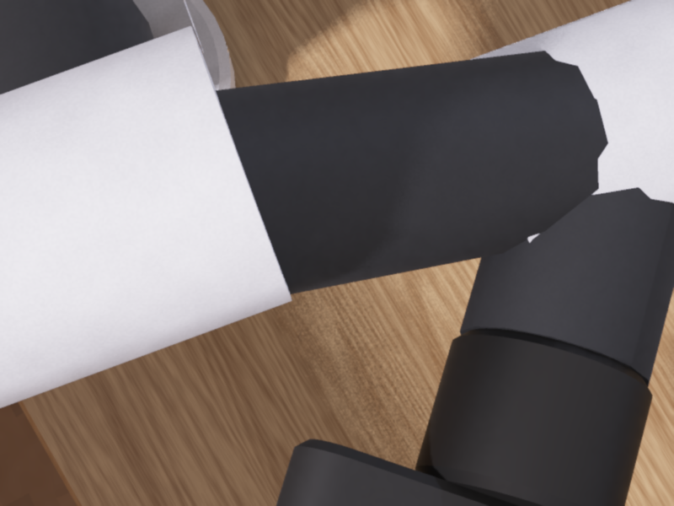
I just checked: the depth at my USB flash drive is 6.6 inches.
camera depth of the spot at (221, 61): 23.2 inches.
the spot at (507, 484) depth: 15.9 inches.
